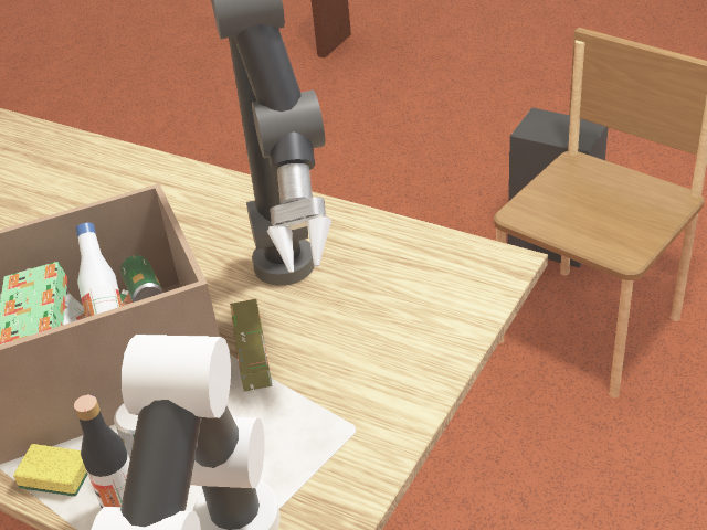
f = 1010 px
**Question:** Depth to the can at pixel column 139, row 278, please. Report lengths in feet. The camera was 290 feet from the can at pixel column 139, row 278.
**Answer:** About 5.5 feet, going by the photo. Is 290 feet a typo?

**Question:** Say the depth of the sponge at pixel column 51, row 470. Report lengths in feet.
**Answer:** 5 feet

